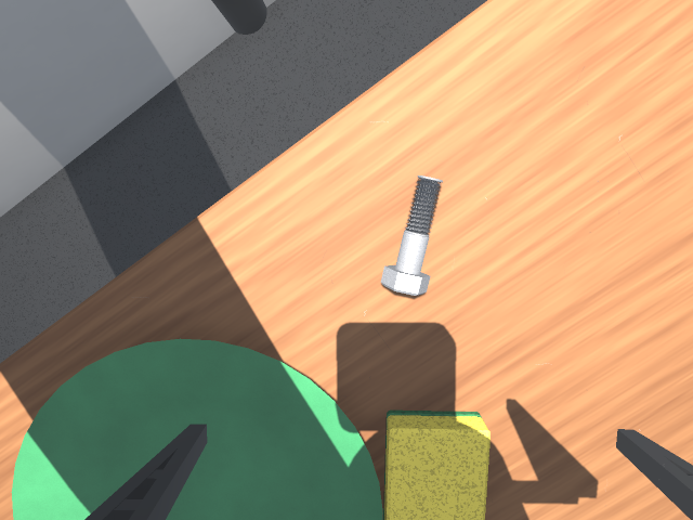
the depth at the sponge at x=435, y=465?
11.4 in
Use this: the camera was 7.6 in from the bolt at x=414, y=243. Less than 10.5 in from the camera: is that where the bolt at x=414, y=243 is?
yes
